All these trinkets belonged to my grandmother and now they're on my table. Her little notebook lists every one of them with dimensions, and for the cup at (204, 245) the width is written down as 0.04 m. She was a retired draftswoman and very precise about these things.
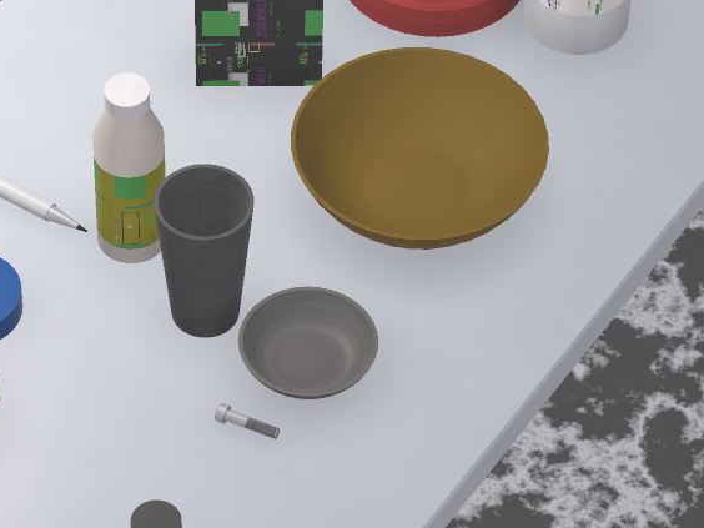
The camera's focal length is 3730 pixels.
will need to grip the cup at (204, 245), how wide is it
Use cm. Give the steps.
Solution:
Actual size = 4.0 cm (from the question)
No estimate is needed, so the answer is 4.0 cm.
